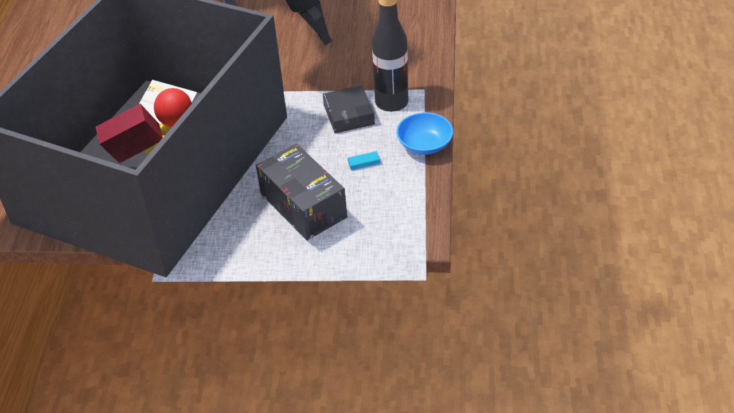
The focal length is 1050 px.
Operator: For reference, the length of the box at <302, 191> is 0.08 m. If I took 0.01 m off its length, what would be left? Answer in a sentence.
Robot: Going by the figure you gave, it's 0.07 m.
